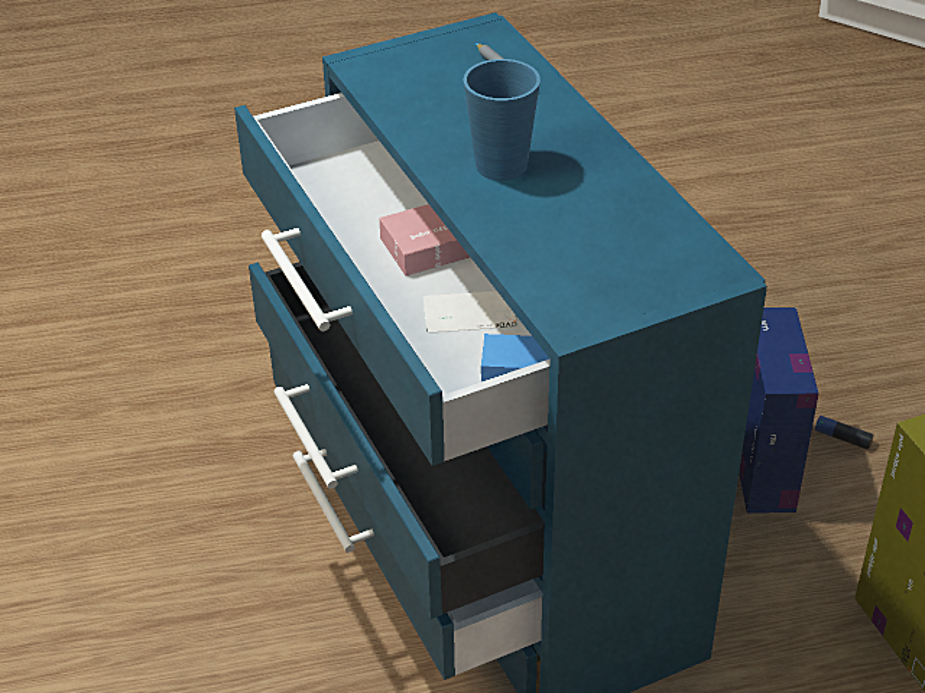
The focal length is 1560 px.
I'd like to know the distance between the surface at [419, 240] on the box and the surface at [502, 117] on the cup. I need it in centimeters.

About 17 cm

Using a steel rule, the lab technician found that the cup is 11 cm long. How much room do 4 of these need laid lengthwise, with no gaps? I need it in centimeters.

44 cm

